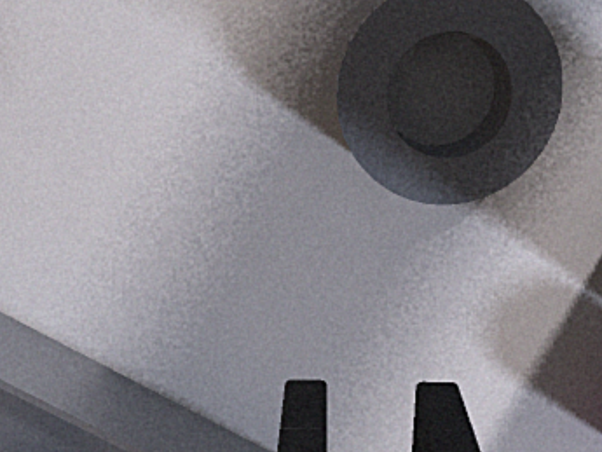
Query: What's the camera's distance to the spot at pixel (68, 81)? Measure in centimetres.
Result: 18.8 centimeters
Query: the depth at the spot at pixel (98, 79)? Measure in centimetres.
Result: 18.7 centimeters
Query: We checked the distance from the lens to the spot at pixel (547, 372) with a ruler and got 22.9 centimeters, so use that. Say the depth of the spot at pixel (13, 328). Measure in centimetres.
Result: 22.7 centimeters
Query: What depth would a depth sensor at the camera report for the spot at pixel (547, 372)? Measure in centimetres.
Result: 22.9 centimeters
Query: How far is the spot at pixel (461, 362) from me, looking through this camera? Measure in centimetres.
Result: 22.9 centimeters
